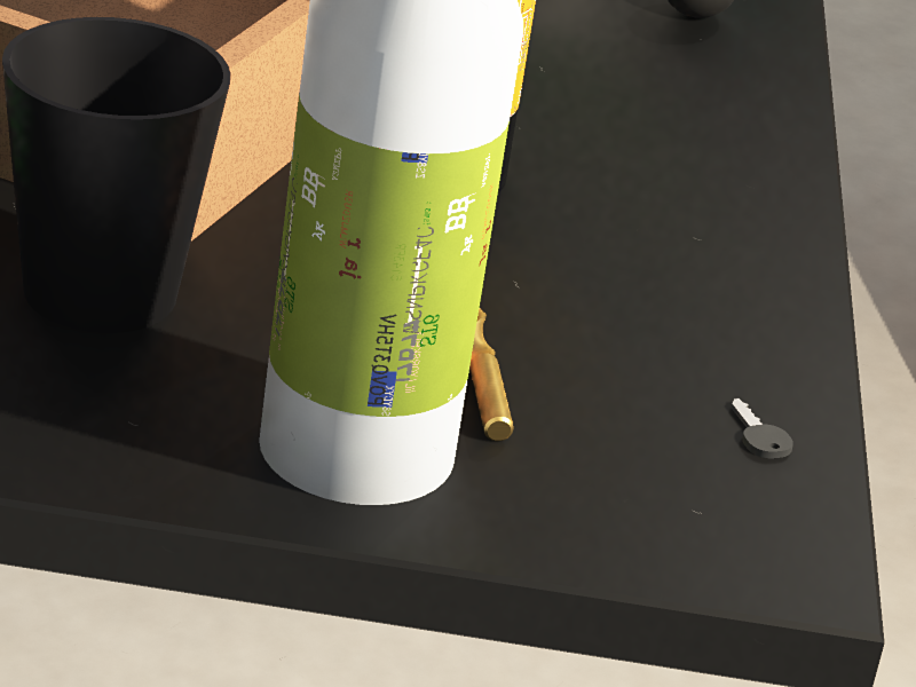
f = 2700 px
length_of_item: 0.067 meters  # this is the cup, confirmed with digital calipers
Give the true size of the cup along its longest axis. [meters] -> 0.067 meters end to end.
